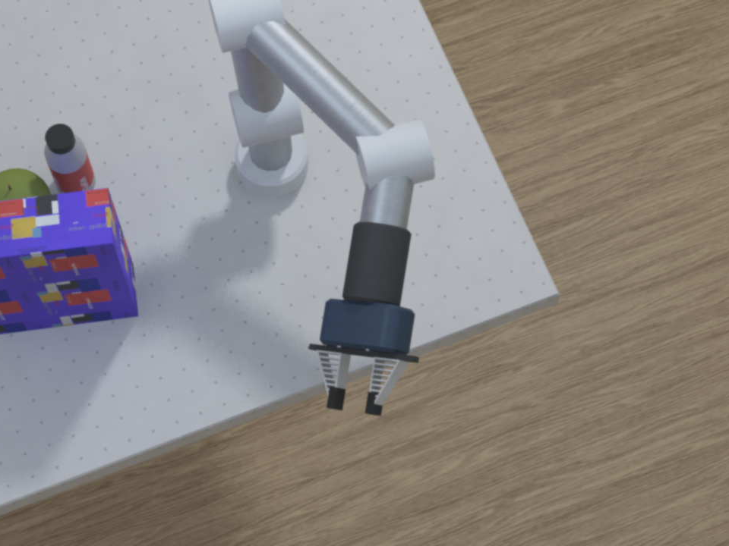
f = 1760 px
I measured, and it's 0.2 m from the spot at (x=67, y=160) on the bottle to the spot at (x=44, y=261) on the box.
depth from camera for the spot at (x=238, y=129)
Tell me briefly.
The camera is 2.1 m from the spot at (x=238, y=129).
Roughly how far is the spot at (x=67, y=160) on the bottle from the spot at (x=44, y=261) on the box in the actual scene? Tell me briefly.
I'll go with the given 0.2 m.
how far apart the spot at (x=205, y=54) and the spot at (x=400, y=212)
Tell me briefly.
I get 0.5 m.
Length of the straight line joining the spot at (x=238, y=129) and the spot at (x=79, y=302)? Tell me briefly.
0.3 m
